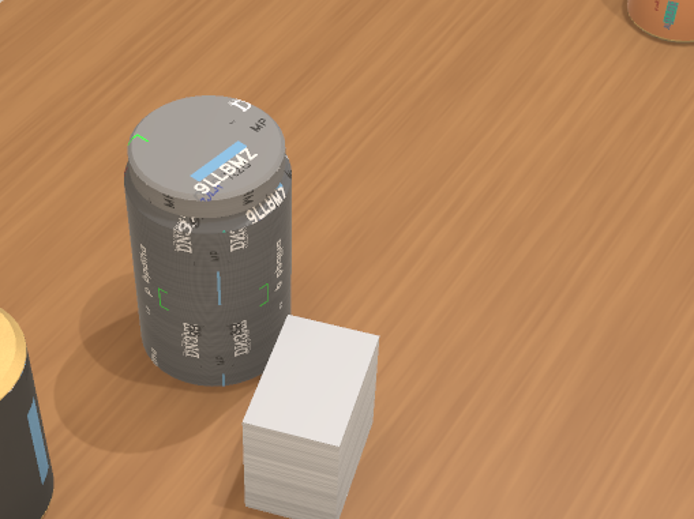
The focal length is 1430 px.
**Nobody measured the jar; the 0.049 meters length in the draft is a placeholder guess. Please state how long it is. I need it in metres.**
The span of the jar along its longest direction is 0.152 meters.

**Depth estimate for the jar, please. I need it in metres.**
The distance between the lens and the jar is 0.666 meters.

